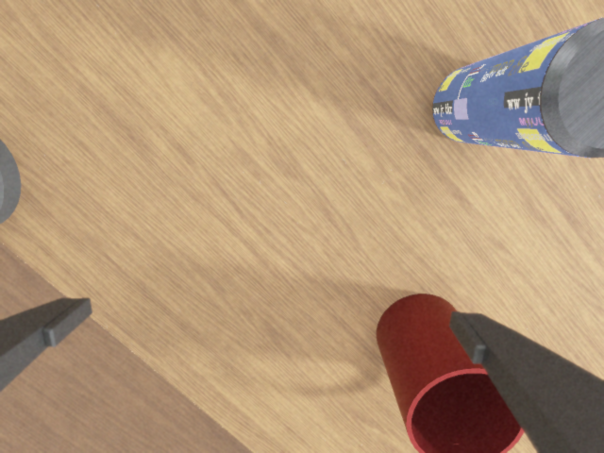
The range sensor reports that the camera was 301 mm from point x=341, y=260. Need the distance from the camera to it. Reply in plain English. That's 301 mm.
